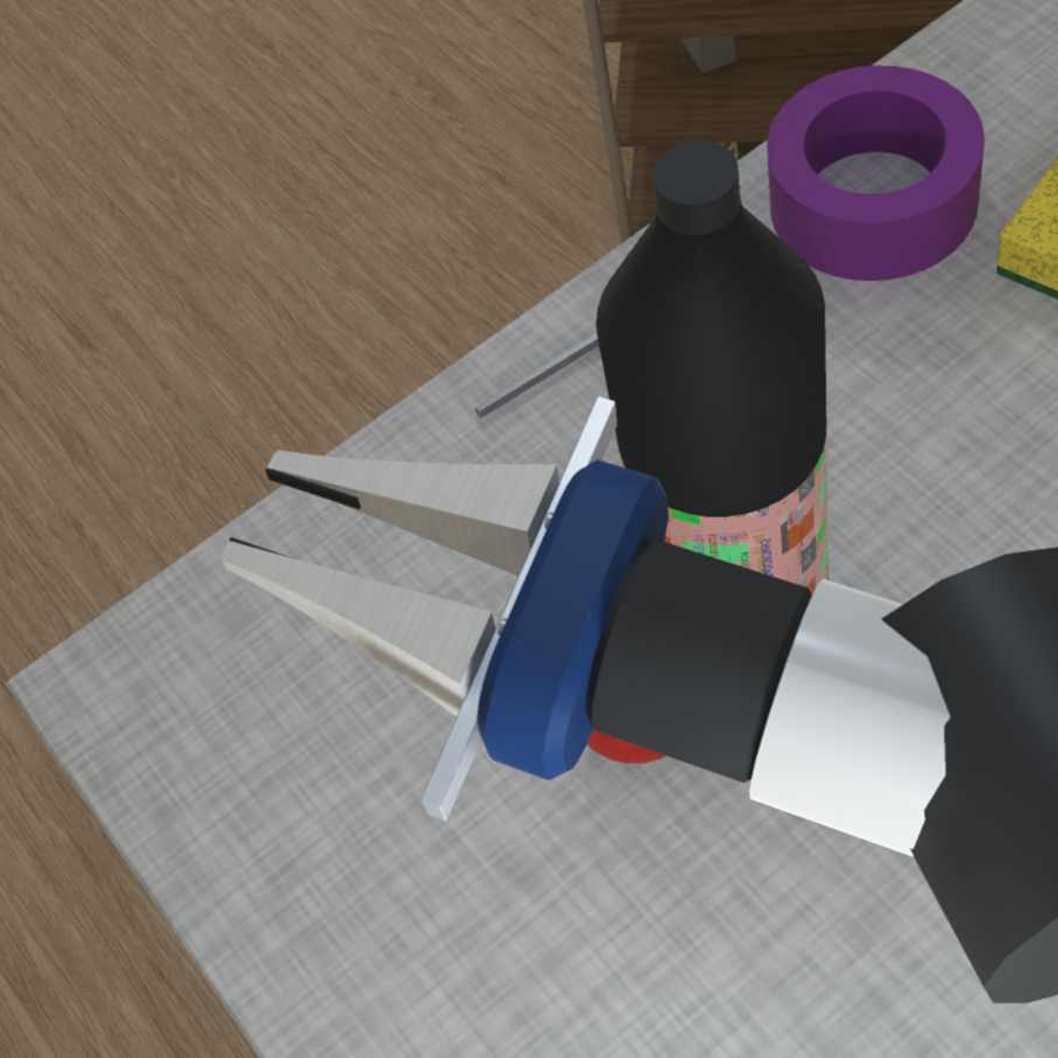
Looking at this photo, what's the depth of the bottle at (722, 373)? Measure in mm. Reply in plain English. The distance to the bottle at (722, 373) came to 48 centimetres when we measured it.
The camera is separated from the bottle at (722, 373) by 480 mm.

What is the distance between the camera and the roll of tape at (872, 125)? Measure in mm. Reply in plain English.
The distance from the camera to the roll of tape at (872, 125) is 741 mm.

